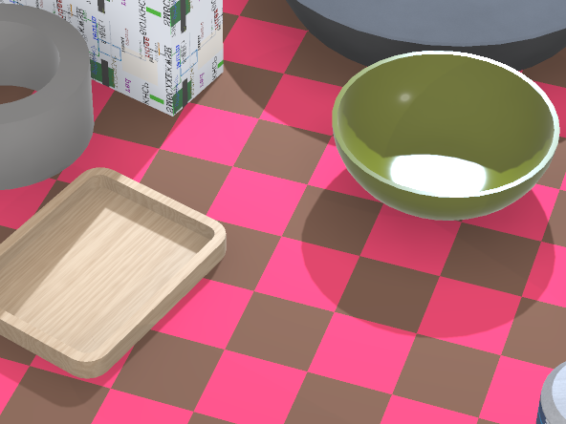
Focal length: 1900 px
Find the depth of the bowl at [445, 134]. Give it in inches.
~42.9 inches
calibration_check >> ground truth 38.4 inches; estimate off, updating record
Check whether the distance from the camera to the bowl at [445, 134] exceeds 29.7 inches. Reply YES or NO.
YES
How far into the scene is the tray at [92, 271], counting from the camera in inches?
~35.4 inches
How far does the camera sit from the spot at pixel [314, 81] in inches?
~39.8 inches
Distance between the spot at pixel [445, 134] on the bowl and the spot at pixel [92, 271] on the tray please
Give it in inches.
~7.9 inches
